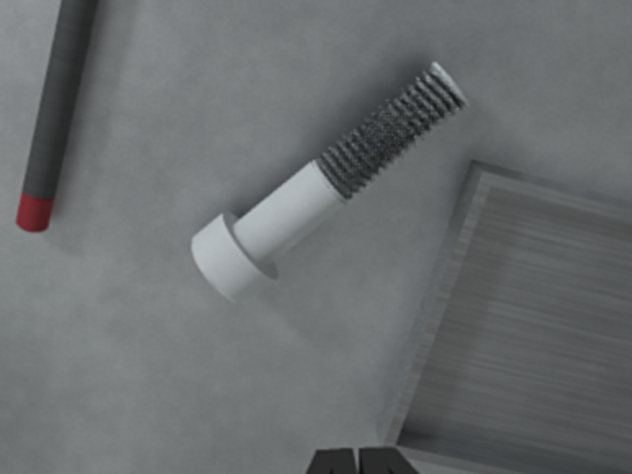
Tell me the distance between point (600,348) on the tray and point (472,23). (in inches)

4.4

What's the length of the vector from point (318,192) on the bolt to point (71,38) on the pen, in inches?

3.1

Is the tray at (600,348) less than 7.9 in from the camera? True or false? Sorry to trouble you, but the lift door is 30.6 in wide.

false

